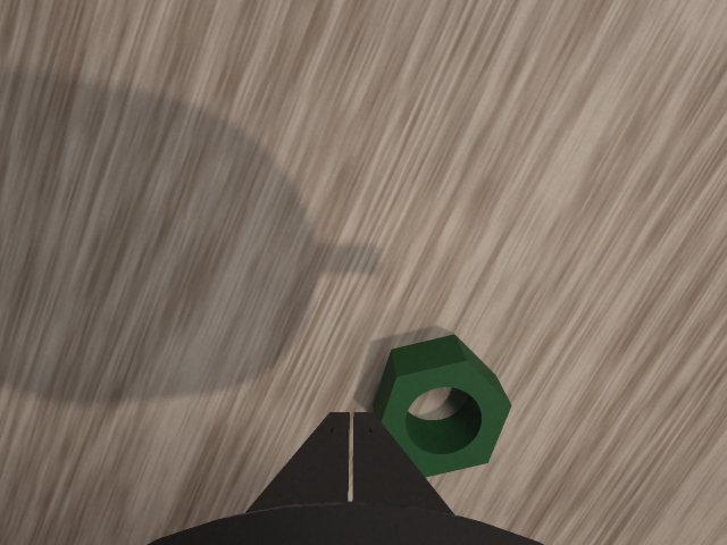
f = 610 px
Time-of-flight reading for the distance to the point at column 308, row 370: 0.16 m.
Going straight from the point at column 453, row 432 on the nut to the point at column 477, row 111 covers 0.081 m.
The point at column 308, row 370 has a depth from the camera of 0.16 m.
